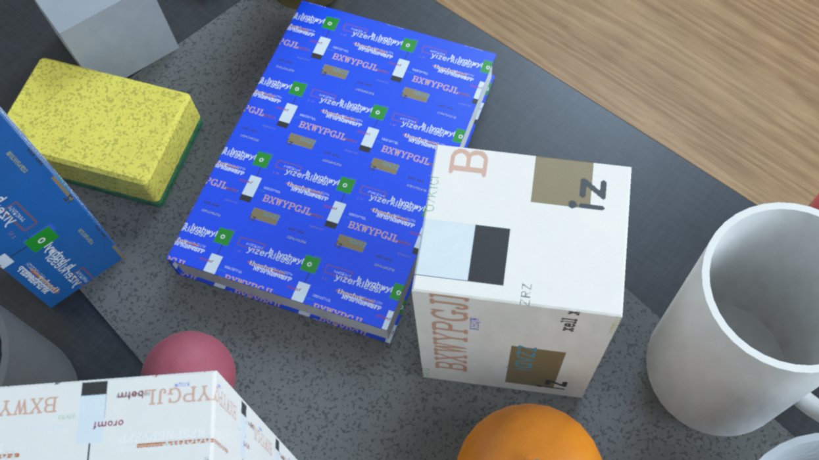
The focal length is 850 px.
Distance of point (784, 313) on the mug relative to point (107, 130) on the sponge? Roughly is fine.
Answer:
38 cm
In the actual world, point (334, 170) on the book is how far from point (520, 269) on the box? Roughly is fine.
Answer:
17 cm
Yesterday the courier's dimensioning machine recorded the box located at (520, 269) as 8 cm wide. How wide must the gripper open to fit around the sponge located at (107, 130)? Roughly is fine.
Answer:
6 cm
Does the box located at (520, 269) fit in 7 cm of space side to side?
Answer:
no
